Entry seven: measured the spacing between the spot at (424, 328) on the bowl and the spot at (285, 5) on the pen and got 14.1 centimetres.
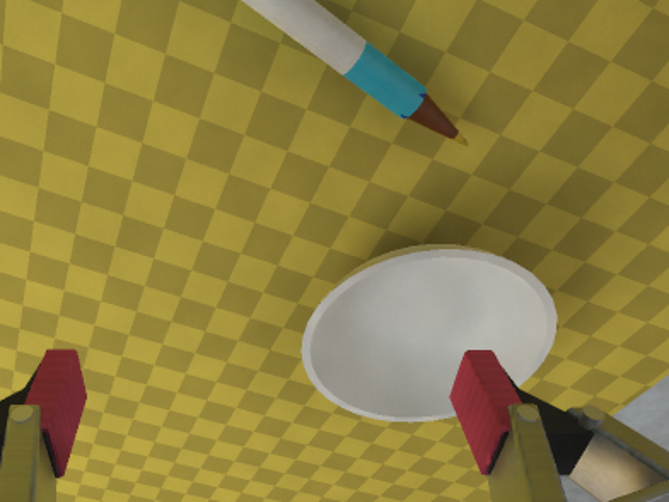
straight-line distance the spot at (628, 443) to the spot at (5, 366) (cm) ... 25
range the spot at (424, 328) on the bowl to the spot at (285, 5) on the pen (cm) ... 14.1
